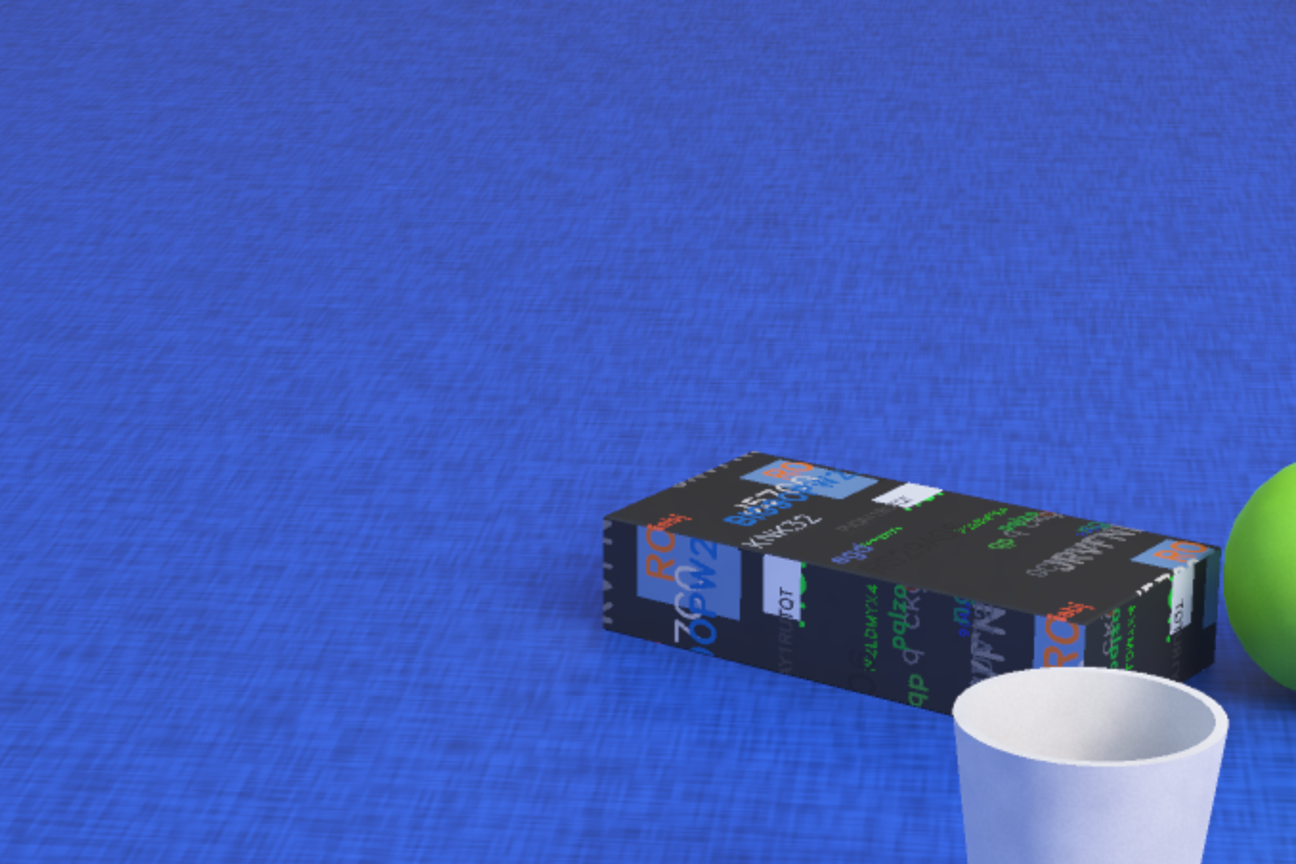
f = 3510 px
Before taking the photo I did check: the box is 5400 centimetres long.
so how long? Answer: About 20.1 centimetres, going by the photo. Is 5400 centimetres a typo?
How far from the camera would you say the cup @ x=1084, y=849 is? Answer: 85.1 centimetres.
